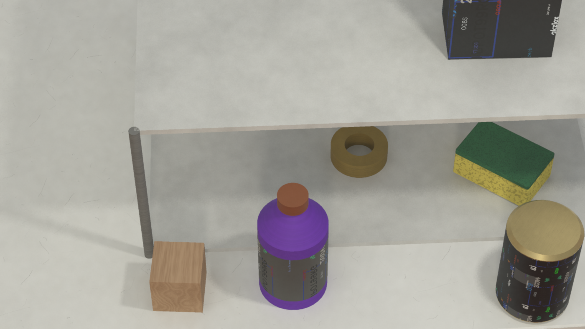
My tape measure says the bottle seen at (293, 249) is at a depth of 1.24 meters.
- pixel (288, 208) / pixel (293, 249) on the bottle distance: 0.04 meters
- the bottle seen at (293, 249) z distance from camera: 1.24 meters
